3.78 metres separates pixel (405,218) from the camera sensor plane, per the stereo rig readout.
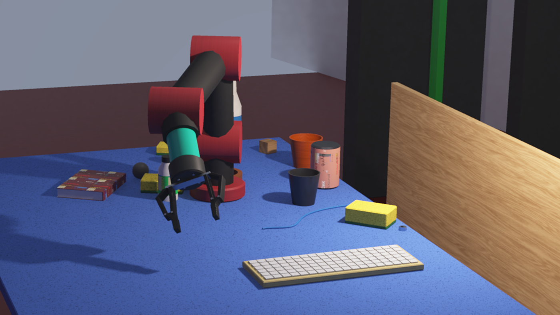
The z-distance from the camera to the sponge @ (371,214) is 2.94 metres.
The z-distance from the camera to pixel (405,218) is 3.78 metres.
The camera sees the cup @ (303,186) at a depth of 3.07 metres.
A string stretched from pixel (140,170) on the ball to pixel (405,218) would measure 0.88 metres.
